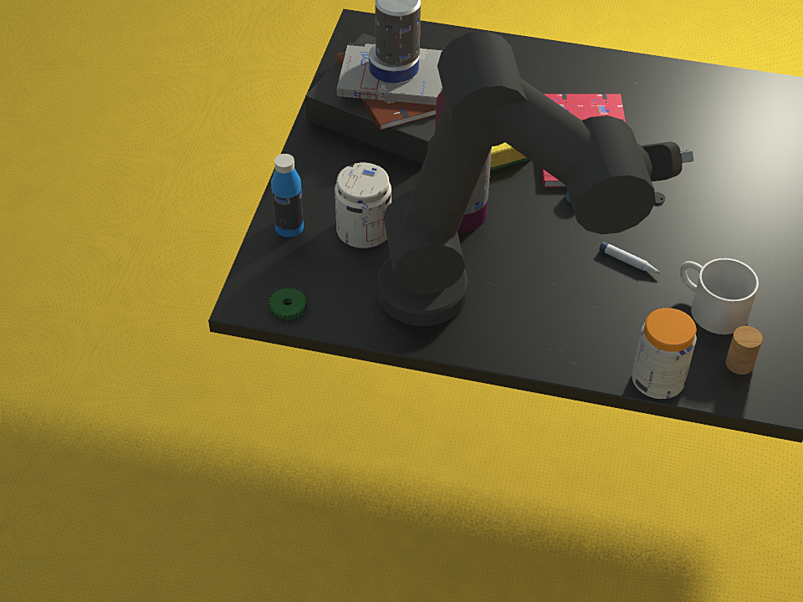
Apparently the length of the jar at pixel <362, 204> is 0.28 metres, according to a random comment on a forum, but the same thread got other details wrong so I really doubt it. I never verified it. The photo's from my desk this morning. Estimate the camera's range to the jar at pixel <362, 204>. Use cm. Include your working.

Actual size ≈ 13.3 cm
Edge pixels: (363, 163), (363, 247)
Size in the image = 247 - 163 = 84 px
Focal length ≈ 1360 px
Depth = focal length × actual size / size in the image = 1360 × 13.3 / 84 = 215.3 cm
